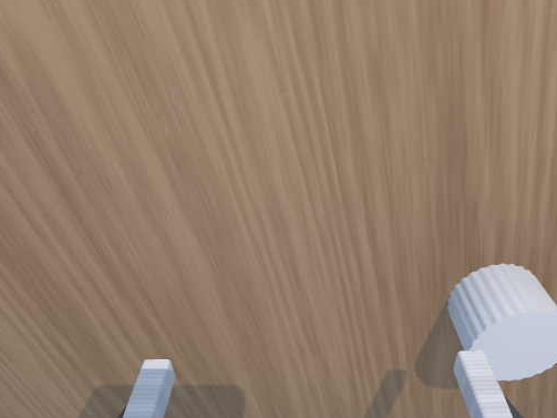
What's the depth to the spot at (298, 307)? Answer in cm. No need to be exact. approx. 17 centimeters
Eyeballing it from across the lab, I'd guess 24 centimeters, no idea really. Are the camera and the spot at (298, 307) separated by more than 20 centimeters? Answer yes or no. no
